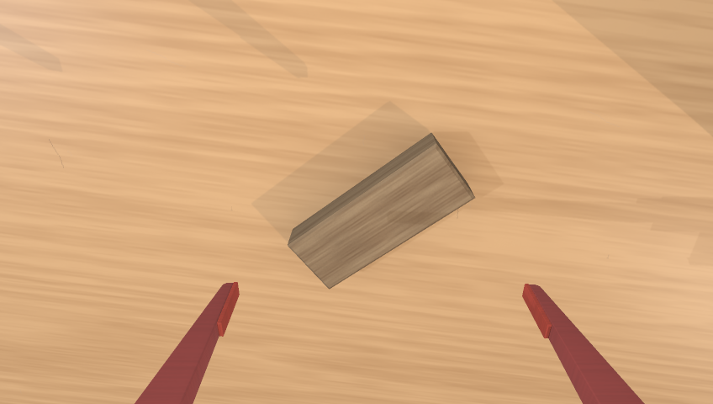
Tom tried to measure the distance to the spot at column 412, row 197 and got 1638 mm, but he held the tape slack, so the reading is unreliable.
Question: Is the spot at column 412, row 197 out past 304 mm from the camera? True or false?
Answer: false

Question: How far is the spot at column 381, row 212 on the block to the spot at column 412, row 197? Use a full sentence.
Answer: From the spot at column 381, row 212 on the block to the spot at column 412, row 197 it is 16 mm.

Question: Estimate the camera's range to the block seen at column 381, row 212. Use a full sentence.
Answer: In camera coordinates, the block seen at column 381, row 212 has a depth of 204 mm.

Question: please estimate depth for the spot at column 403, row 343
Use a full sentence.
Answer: The camera sees the spot at column 403, row 343 at a depth of 263 mm.

